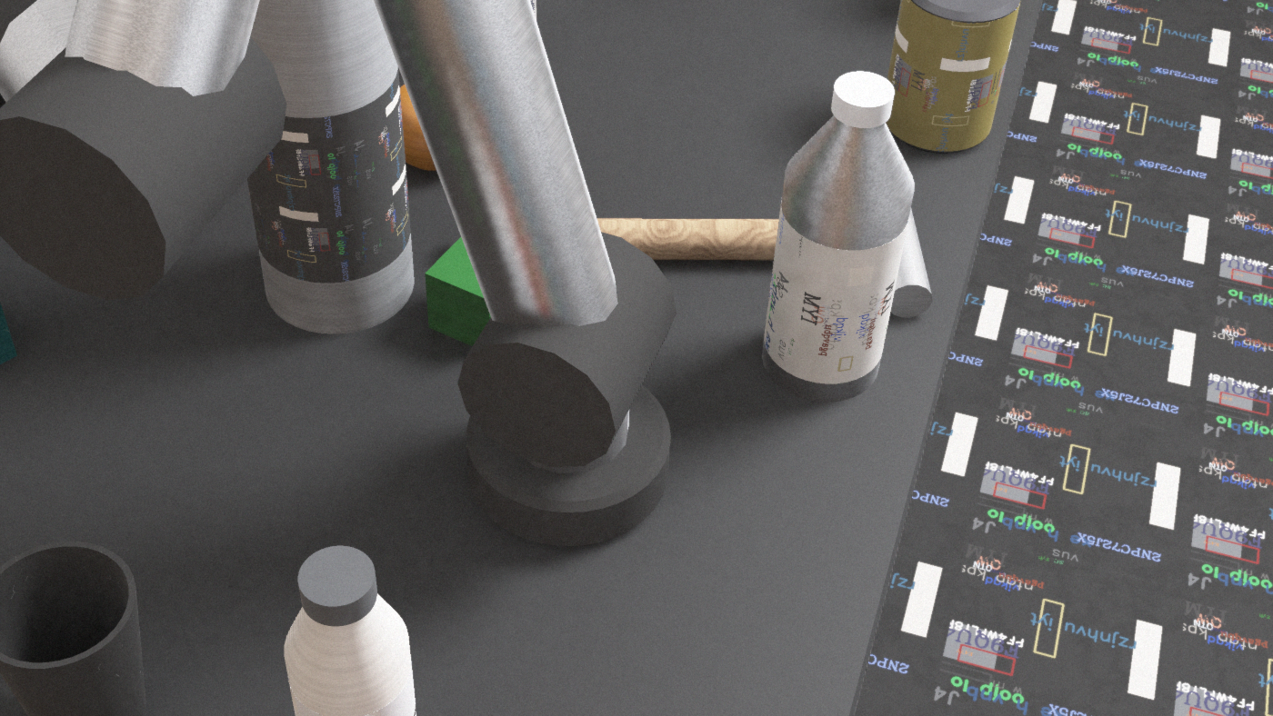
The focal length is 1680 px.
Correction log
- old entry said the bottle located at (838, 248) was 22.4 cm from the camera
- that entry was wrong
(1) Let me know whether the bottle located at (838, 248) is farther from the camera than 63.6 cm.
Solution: Yes.
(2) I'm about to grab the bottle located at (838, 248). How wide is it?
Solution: 6.6 cm.
